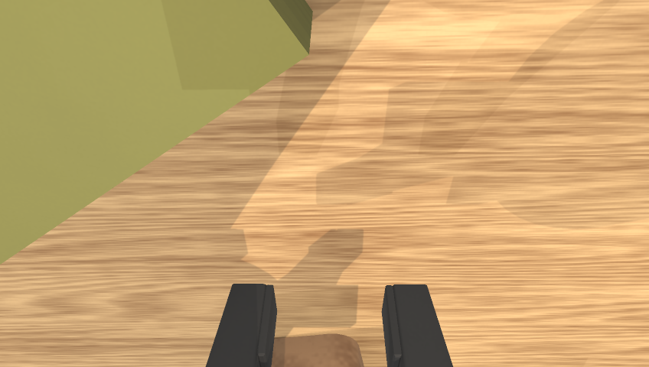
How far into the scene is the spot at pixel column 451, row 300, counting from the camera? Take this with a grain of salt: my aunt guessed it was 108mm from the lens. around 154mm
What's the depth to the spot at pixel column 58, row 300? around 156mm
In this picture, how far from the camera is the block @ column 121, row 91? around 76mm
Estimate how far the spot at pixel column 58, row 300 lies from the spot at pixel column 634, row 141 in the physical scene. around 194mm
